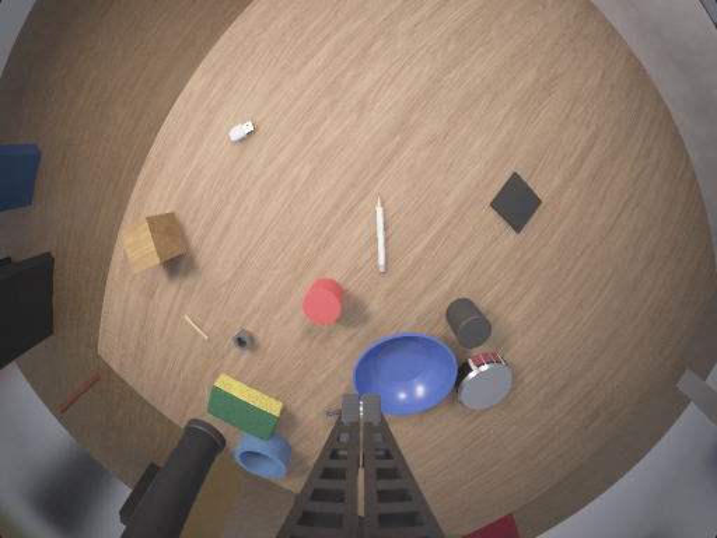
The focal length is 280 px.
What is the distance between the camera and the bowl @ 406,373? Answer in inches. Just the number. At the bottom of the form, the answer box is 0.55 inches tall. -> 14.1
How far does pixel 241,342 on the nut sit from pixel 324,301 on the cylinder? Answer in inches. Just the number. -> 6.1
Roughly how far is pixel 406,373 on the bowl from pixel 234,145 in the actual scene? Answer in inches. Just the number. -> 14.4
